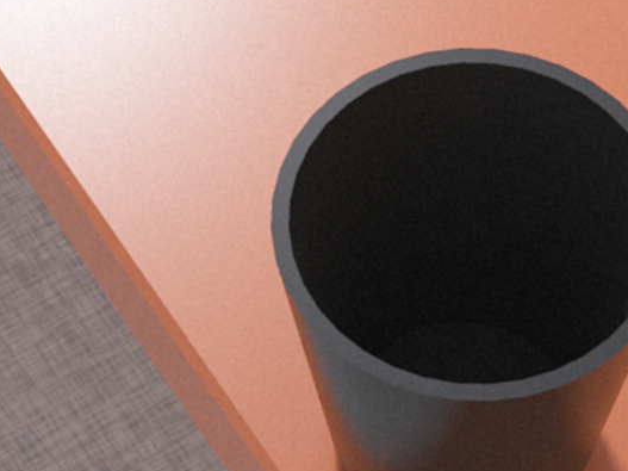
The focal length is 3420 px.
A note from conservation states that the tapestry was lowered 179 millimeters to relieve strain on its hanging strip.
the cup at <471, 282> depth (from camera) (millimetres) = 640
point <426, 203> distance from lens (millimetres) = 620
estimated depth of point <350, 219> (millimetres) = 610
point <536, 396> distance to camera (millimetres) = 560
